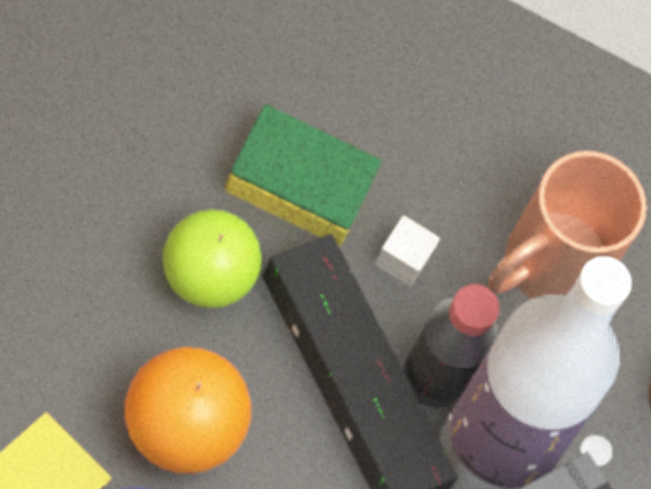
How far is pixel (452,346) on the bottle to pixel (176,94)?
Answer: Around 1 foot.
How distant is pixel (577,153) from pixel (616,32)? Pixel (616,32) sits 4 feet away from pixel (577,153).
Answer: 4 feet.
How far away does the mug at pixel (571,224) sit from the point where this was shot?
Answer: Around 9 feet.
